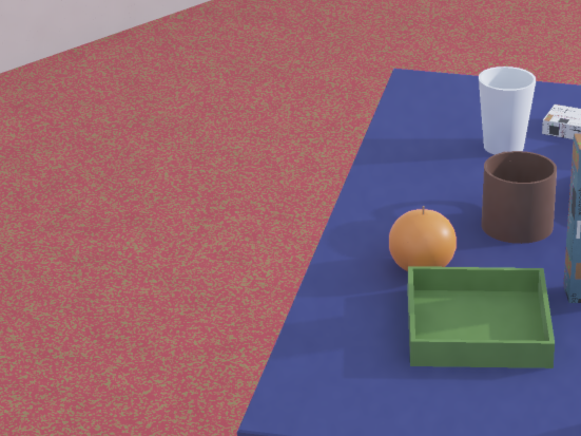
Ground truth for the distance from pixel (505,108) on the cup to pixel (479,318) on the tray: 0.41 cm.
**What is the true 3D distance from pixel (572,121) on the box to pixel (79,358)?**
1.34 m

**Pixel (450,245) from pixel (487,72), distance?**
0.37 m

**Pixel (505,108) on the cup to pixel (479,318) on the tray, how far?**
It looks closer to 0.41 m, so I'd double-check that 0.41 cm.

